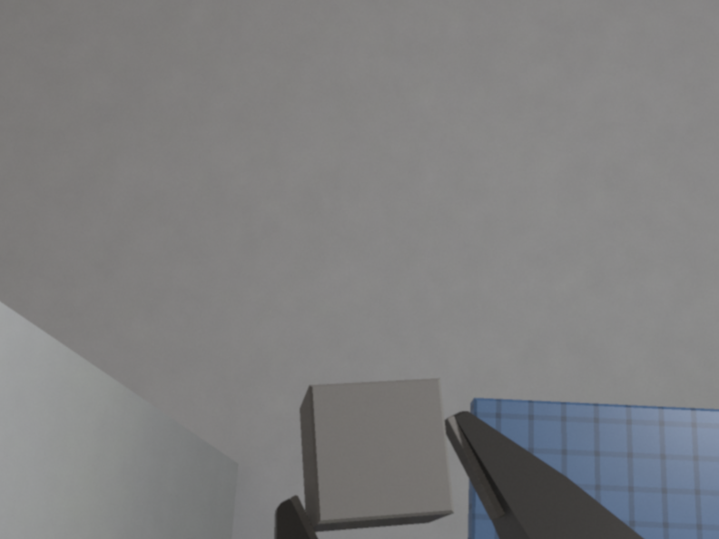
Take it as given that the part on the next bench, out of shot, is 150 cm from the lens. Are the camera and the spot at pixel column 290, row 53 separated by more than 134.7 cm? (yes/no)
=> Yes.
